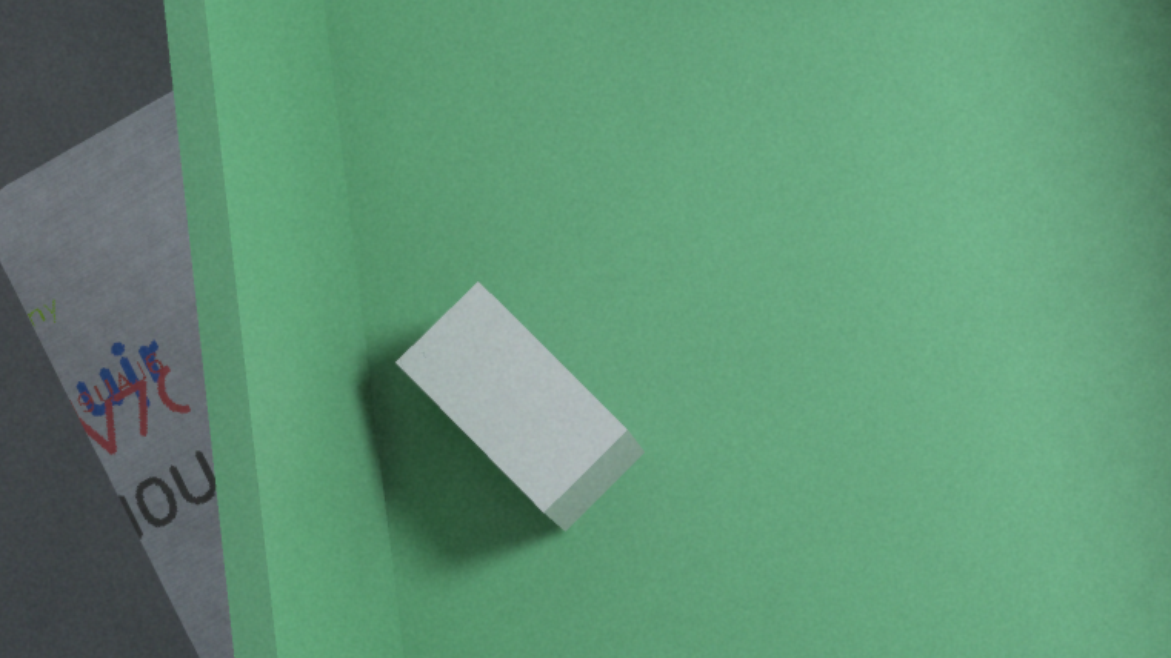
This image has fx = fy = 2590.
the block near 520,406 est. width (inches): 1.5
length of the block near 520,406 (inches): 3.2
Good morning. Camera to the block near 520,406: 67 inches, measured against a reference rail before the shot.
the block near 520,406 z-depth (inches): 67
